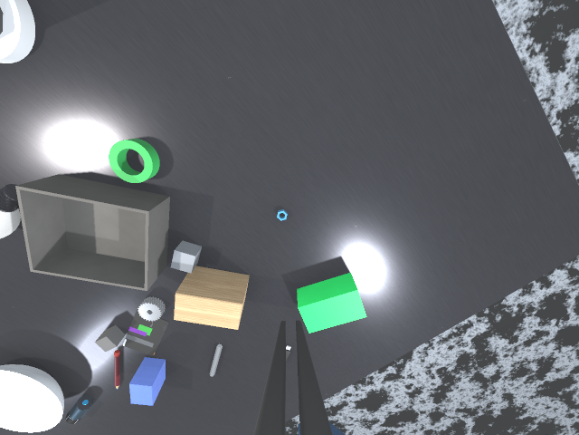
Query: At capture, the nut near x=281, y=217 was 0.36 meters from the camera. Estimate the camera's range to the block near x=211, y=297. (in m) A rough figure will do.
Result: 0.34 meters from the camera.
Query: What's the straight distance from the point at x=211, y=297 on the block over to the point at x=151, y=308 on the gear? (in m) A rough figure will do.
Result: I get 0.14 meters.
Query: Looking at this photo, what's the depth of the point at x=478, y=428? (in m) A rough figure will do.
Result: 1.9 meters from the camera.
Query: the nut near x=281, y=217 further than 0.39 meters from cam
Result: no
